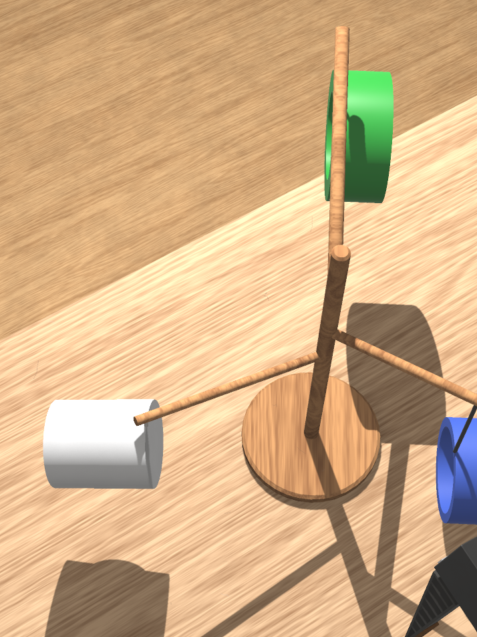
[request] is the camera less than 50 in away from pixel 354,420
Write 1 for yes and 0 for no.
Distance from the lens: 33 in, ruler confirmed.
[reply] 1
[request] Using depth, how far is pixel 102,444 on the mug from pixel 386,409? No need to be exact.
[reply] ~11 in.
